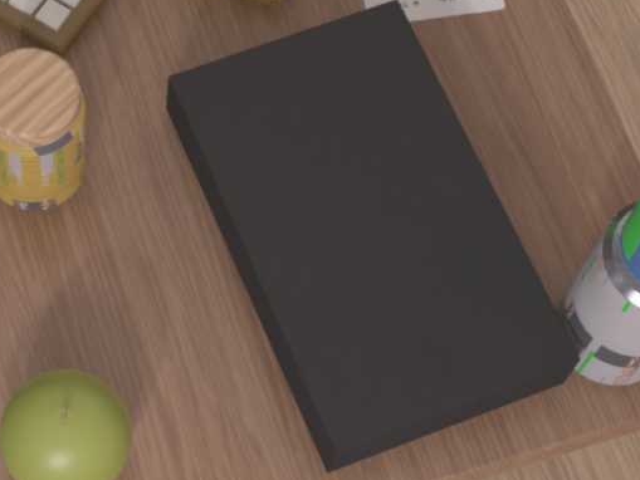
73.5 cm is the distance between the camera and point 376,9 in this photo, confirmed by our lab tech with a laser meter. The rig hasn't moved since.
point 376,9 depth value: 73.5 cm
